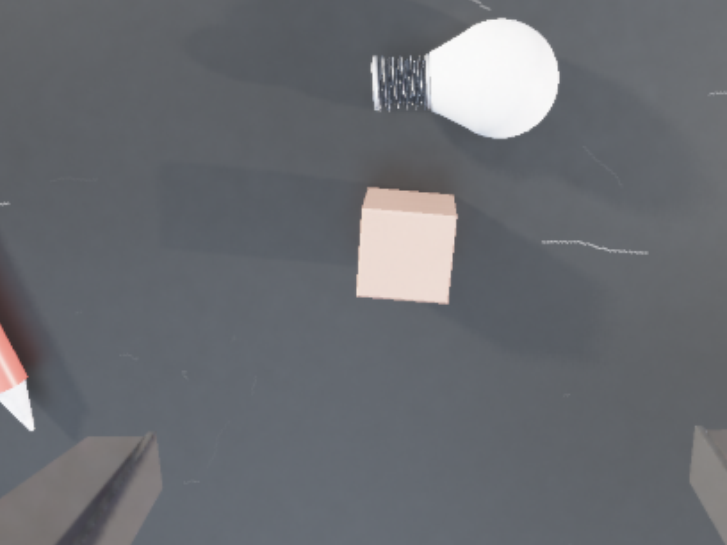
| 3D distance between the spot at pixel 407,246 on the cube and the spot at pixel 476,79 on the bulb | 45 mm |
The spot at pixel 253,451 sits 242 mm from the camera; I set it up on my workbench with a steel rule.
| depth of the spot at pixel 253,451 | 242 mm |
